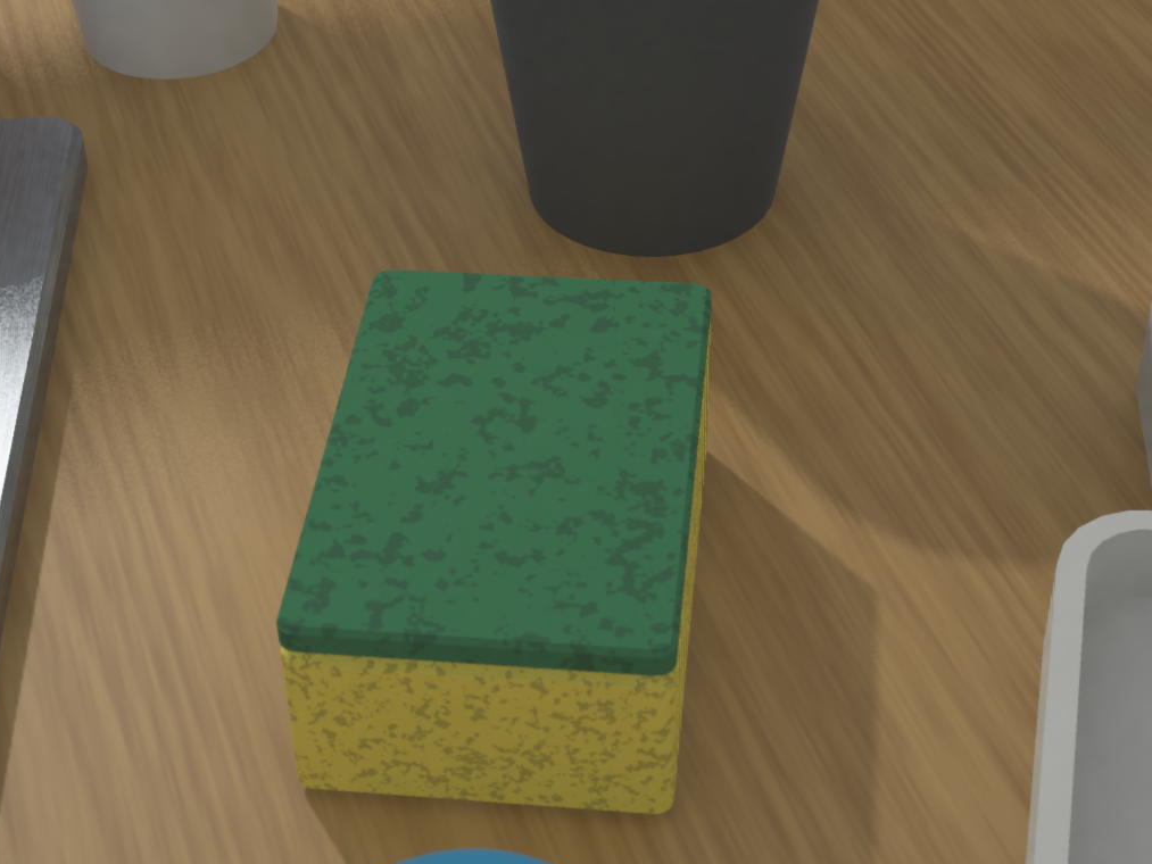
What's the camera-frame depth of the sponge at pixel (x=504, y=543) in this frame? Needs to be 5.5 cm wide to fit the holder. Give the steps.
Real size ≈ 6.6 cm
Opposite edges: (305, 521), (695, 550)
Size in pixels = √((695 − 305)² + (550 − 521)²) = 391 px
Focal length ≈ 2310 px
Depth = focal length × real size / size in pixels = 2310 × 6.6 / 391 = 39.0 cm
